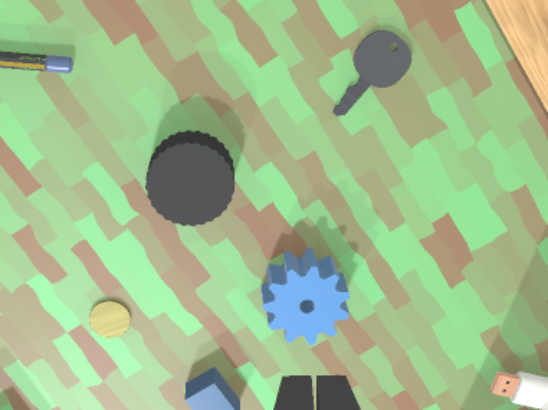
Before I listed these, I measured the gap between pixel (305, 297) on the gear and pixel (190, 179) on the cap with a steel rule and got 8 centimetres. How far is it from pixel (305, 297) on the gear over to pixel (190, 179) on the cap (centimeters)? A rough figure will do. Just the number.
8
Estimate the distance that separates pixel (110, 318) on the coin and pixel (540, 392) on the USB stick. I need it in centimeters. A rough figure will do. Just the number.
22
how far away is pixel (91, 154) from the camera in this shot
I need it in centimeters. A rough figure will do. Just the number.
40
